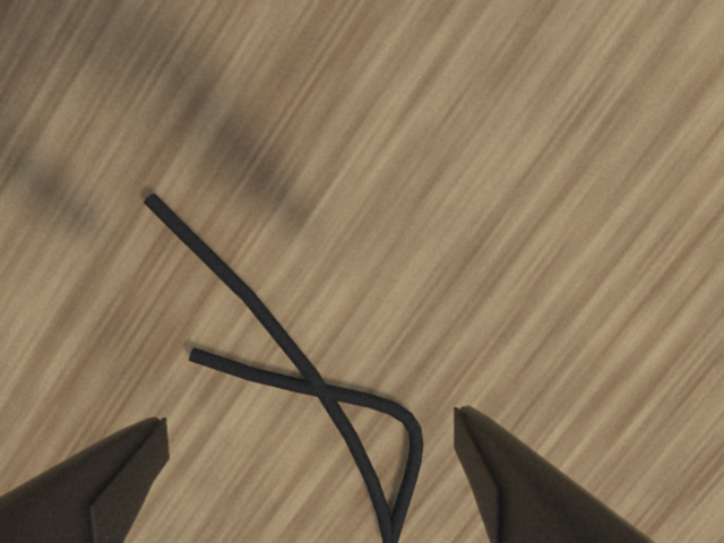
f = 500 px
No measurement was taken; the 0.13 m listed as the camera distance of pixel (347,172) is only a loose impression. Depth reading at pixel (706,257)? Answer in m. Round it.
0.19
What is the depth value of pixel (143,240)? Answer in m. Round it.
0.19
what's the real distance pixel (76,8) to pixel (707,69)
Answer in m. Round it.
0.23
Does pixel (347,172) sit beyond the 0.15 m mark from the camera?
Yes
